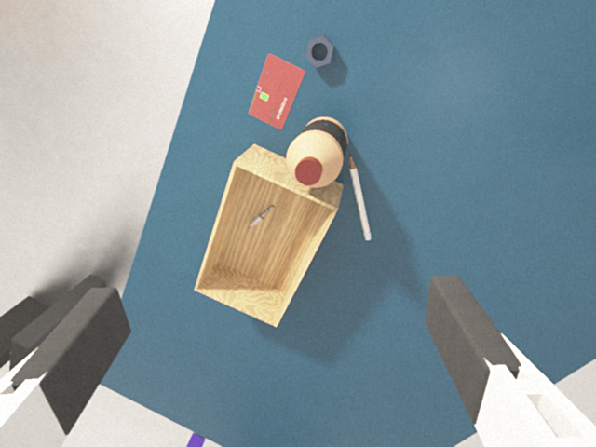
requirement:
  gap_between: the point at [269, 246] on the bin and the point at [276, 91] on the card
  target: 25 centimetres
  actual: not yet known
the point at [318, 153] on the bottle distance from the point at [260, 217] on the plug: 20.5 centimetres
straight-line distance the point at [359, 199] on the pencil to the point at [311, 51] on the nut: 21.4 centimetres
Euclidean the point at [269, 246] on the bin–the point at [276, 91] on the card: 25.4 centimetres
